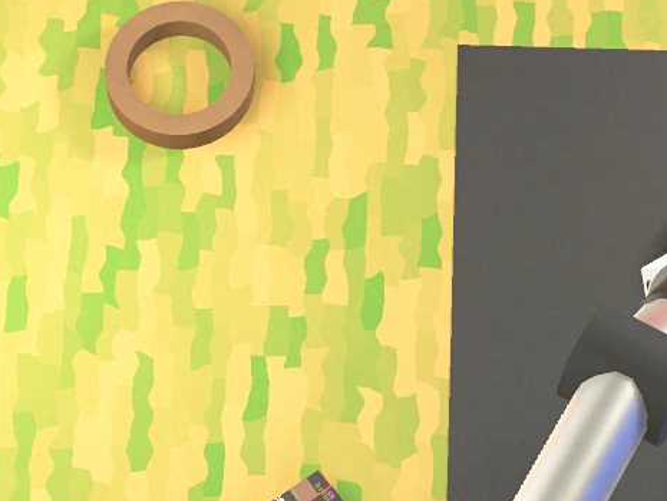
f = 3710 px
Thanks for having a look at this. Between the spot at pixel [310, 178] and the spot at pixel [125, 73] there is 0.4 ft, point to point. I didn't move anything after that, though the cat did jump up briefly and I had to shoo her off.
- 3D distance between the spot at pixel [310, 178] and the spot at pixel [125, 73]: 0.4 ft
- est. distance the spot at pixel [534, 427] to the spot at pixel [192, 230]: 0.7 ft
